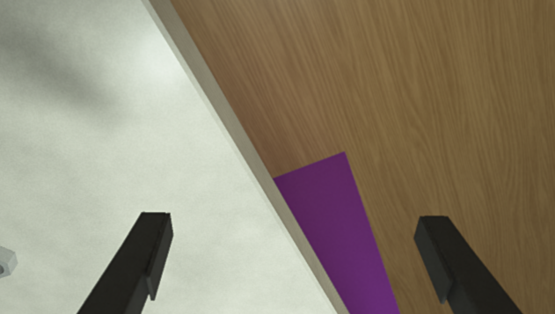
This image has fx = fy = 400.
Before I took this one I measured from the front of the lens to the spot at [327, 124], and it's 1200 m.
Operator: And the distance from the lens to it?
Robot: That 1200 m doesn't fit this picture. I'd estimate 1216 mm.
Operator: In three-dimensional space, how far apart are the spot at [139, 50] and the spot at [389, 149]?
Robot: 1193 mm
